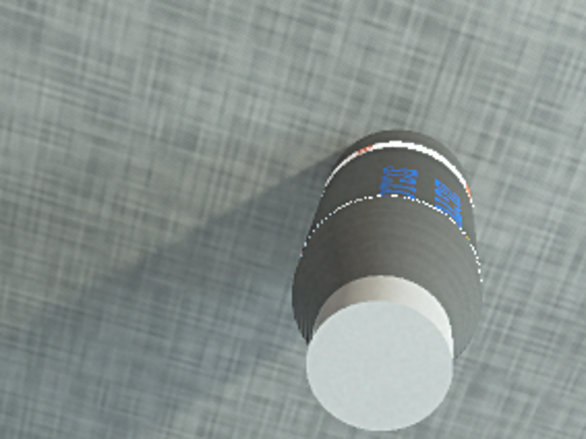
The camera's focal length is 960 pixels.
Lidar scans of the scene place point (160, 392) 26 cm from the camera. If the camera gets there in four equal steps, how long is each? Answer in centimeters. 6.5 cm
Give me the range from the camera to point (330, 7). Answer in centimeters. 22 cm
